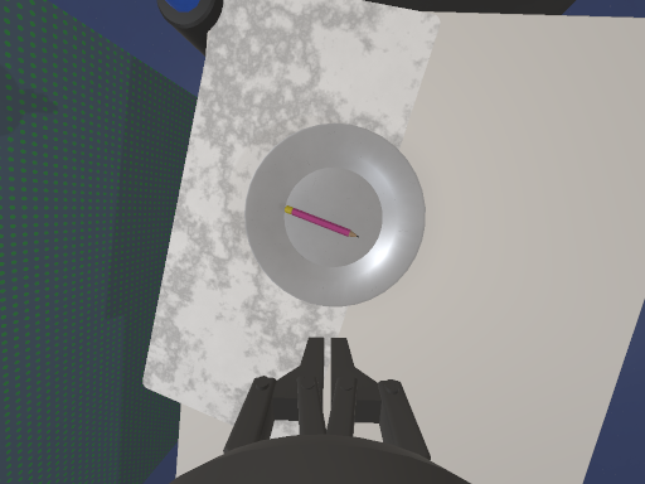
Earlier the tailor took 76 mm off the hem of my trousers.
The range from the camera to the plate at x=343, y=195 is 361 mm.
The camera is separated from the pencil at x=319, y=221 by 361 mm.
